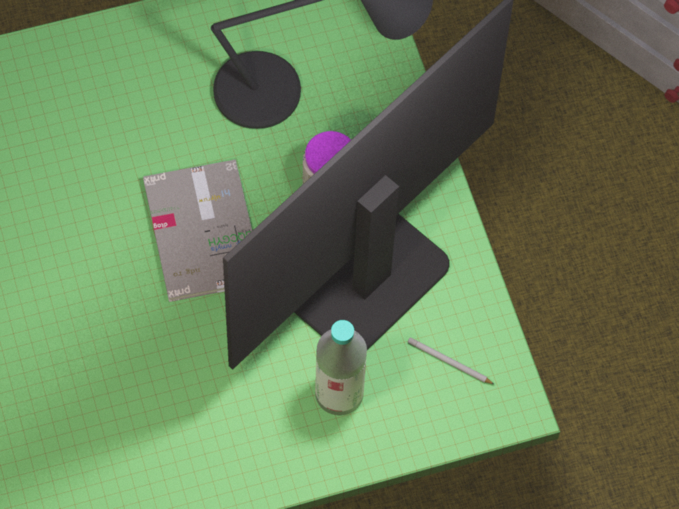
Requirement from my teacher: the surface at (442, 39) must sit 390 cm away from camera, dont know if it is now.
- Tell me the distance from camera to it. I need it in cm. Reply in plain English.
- I'd say 436 cm.
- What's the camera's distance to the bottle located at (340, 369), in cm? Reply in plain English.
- Looks like 313 cm.
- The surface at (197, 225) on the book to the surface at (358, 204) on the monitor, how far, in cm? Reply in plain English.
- roughly 36 cm
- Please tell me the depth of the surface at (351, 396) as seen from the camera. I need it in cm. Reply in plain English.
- That's 321 cm.
